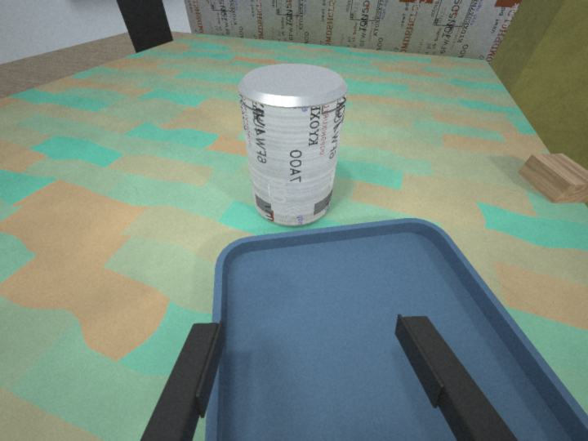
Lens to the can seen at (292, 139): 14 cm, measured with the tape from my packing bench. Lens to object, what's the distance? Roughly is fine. The camera is 14 cm from the can seen at (292, 139).
